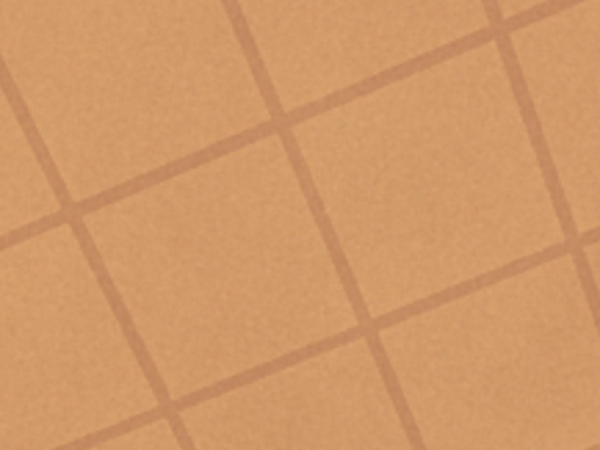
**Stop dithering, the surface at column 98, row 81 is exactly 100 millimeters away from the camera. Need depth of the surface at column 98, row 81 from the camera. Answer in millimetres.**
100 millimeters.

